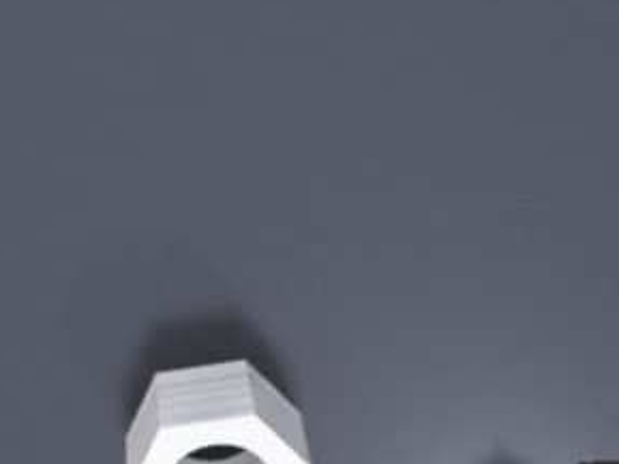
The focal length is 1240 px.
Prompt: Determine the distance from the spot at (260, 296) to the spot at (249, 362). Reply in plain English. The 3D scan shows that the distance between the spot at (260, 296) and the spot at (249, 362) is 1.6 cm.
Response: Going straight from the spot at (260, 296) to the spot at (249, 362) covers 1.6 cm.

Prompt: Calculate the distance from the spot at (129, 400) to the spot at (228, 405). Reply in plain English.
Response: The distance from the spot at (129, 400) to the spot at (228, 405) is 2.4 cm.

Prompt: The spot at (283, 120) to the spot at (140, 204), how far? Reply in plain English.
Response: The straight-line distance between the spot at (283, 120) and the spot at (140, 204) is 3 cm.

